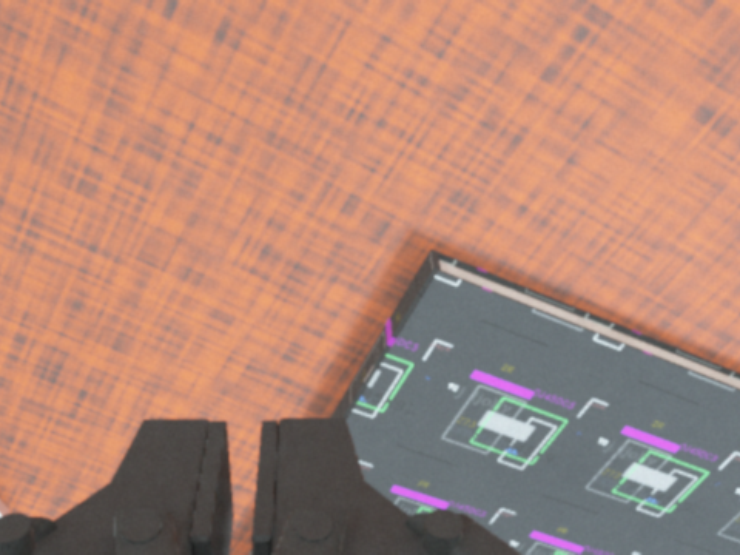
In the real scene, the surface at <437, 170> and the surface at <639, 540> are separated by 0.15 metres, point to point.
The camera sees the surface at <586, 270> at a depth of 0.22 metres.
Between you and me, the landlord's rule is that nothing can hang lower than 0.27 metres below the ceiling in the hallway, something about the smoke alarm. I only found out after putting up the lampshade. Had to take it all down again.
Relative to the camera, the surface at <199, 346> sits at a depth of 0.23 metres.
